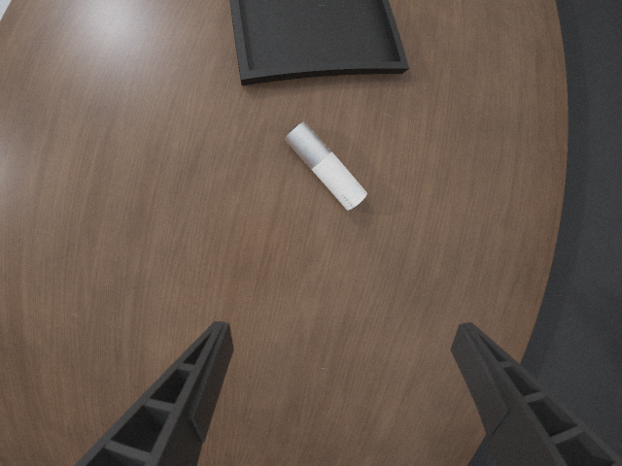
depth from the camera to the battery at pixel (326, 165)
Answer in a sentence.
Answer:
The battery at pixel (326, 165) sits 19.1 cm from the camera.
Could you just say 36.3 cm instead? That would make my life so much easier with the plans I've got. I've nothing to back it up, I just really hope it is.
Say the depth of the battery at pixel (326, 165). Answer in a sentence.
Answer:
The distance from the camera to the battery at pixel (326, 165) is 19.1 cm.
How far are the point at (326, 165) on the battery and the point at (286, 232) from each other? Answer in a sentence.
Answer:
The 3D distance between the point at (326, 165) on the battery and the point at (286, 232) comes to 5.3 cm.
